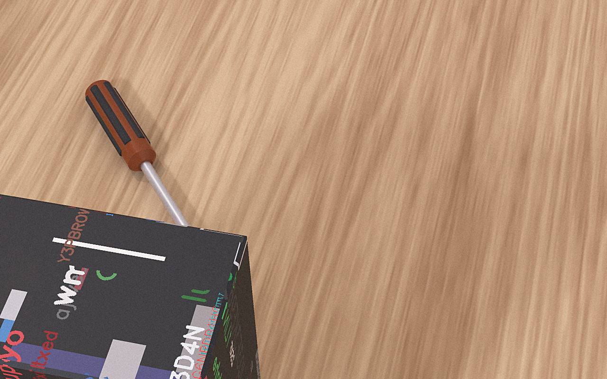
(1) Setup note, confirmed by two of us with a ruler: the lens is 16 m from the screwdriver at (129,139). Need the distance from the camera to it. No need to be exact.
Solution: About 16 in, going by the photo. Is 16 m a typo?
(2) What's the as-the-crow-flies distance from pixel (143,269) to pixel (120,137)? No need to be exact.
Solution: ~9 in
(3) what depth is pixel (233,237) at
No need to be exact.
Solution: ~7 in
